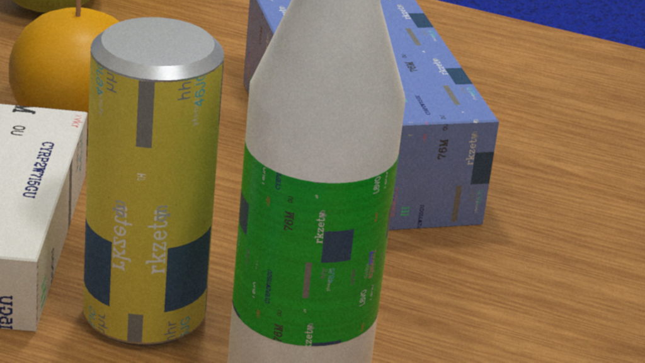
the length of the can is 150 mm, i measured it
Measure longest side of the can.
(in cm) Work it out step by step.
Physical span = 15.0 cm (your figure)
No estimate is needed, so the answer is 15.0 cm.
